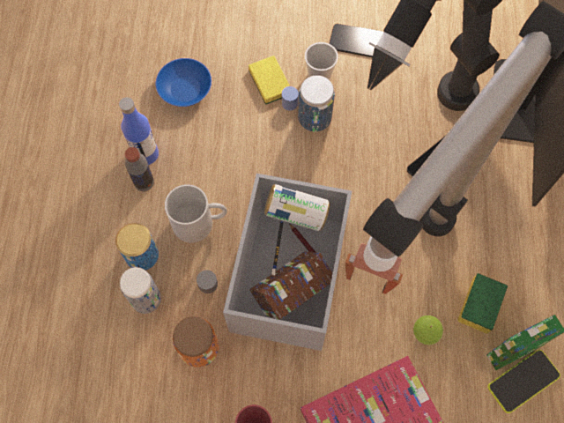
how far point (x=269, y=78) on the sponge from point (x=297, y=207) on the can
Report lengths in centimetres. 43.9 cm
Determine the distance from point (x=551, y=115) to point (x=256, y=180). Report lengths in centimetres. 63.2 cm
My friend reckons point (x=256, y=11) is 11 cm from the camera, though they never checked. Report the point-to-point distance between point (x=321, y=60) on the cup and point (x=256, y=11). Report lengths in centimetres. 23.2 cm
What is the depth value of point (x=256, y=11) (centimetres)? 186.7 cm
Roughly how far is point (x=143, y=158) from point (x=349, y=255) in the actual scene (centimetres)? 57.4 cm
